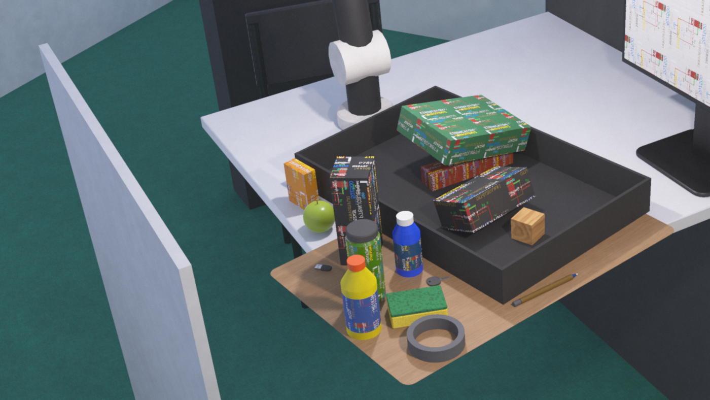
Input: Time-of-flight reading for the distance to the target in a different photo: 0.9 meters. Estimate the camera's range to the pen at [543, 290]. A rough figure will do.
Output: 2 meters
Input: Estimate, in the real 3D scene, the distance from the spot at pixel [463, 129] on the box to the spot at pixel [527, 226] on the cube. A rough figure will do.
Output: 0.3 meters
